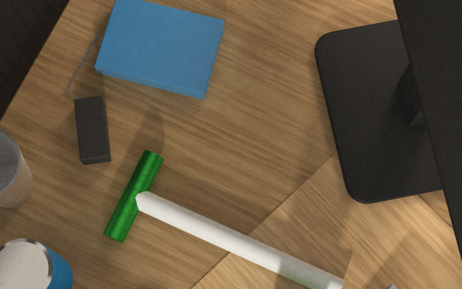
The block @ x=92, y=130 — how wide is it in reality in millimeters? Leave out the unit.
36

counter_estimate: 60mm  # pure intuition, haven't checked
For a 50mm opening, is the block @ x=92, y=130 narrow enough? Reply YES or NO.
YES

